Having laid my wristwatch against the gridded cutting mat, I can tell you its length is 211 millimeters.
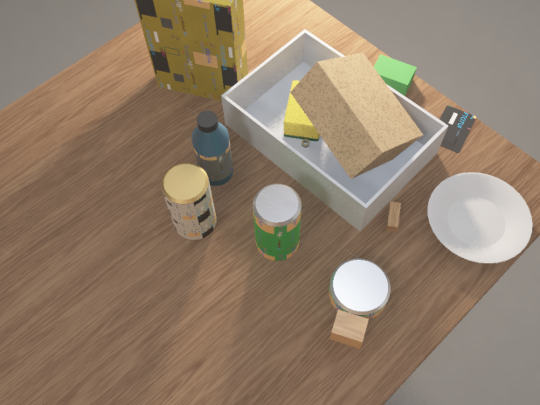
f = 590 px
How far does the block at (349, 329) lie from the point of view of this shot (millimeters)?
800 millimeters
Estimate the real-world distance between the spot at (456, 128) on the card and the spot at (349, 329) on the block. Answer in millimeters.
415 millimeters
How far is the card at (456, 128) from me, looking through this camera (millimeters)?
1000 millimeters
